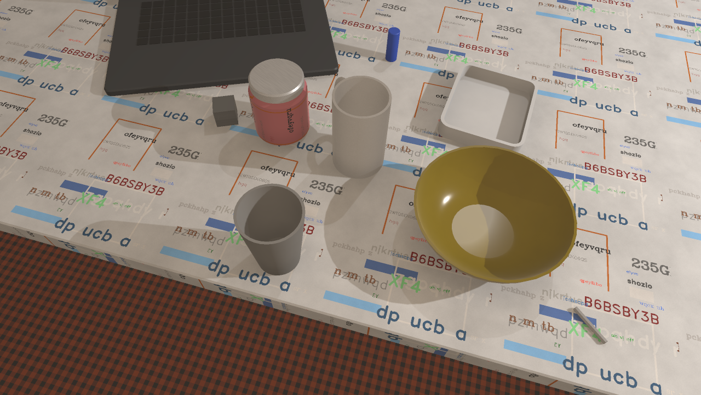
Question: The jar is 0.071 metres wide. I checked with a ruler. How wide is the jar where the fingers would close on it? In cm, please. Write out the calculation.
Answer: Physical size = 7.1 cm (as stated)
No estimate is needed, so the answer is 7.1 cm.
